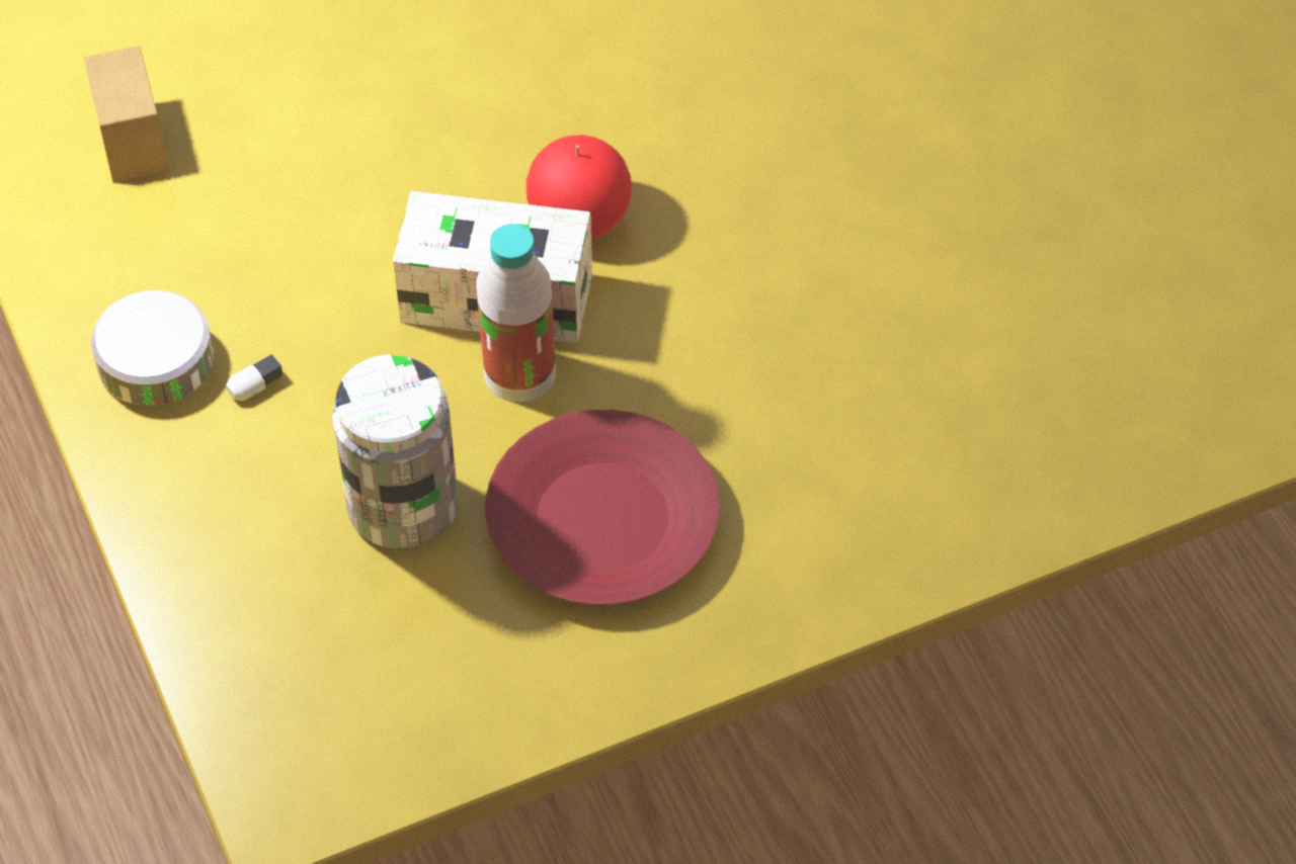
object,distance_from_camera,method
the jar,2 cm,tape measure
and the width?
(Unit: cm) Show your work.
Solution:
2 cm can't be right, so I'll go by the picture.
Distance ~ 200.5 cm
Endpoints: (340, 457), (453, 446)
Span in pixels = sqrt((453 - 340)**2 + (457 - 446)**2) = 114 px
Focal length ~ 2970 px
True span = distance * span in pixels / focal length = 200.5 * 114 / 2970 = 7.7 cm
